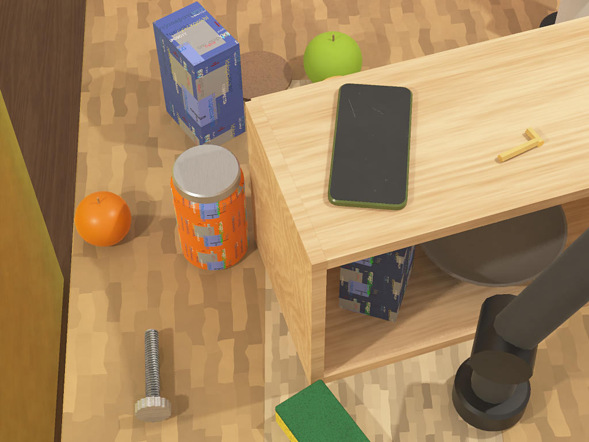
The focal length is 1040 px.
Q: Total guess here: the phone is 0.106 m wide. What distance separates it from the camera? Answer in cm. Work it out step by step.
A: Actual span ≈ 7.5 cm
Edge pixels: (333, 144), (409, 149)
Span in pixels = √((409 − 333)² + (149 − 144)²) = 76 px
Depth = focal length × actual span / span in pixels = 1040 × 7.5 / 76 = 102.6 cm
